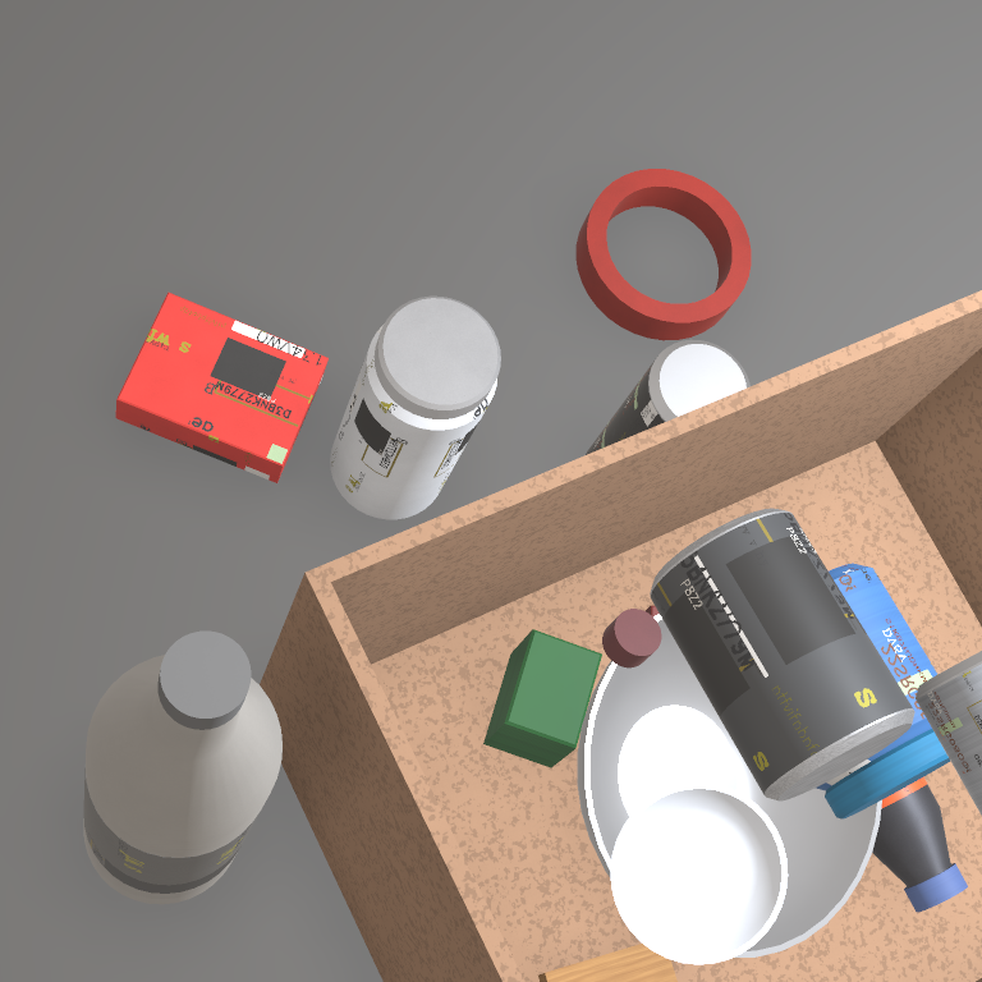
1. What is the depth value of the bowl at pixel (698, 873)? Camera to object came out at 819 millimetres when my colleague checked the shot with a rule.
It's 819 millimetres.
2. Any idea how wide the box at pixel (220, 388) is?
92 millimetres wide.
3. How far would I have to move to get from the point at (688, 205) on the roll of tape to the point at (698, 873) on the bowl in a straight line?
Straight line: 410 millimetres.
